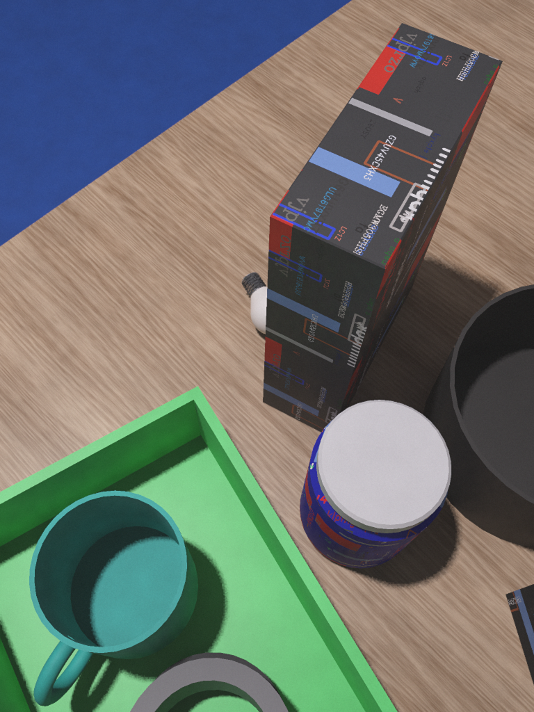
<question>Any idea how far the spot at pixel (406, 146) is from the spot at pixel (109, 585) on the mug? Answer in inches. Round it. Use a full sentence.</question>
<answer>Between the spot at pixel (109, 585) on the mug and the spot at pixel (406, 146), the distance is 14 in.</answer>
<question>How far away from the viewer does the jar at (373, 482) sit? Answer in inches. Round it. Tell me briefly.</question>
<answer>The depth of the jar at (373, 482) is 15 in.</answer>
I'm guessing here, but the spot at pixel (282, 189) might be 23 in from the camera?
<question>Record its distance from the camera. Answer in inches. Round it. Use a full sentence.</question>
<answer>The distance from the camera to the spot at pixel (282, 189) is 25 in.</answer>
